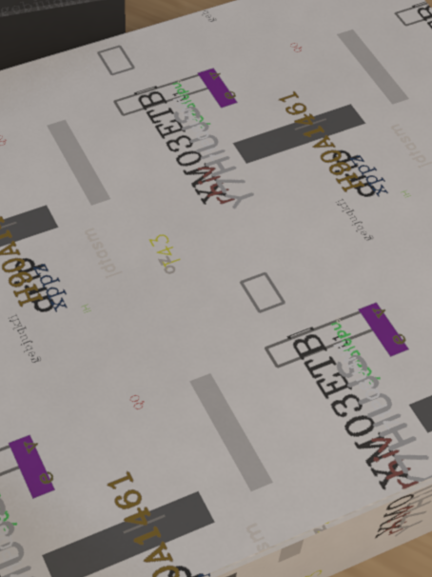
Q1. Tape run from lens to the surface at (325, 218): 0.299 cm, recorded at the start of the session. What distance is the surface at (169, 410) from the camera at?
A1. 0.262 meters

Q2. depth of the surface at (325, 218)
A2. That 0.299 cm doesn't fit this picture. I'd estimate 0.299 meters.

